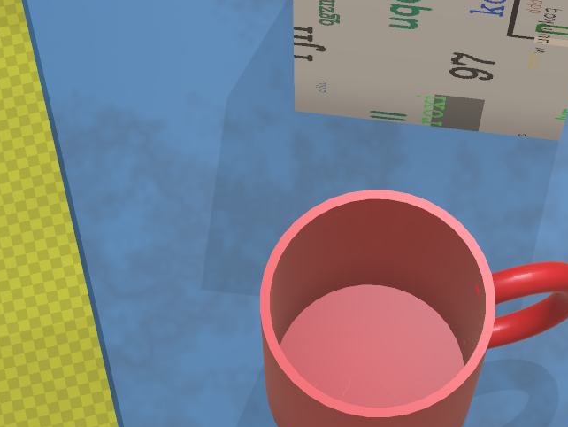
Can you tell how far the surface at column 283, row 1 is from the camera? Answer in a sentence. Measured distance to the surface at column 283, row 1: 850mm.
No need to estimate: it's 850mm.
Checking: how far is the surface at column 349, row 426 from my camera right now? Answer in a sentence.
That's 715mm.
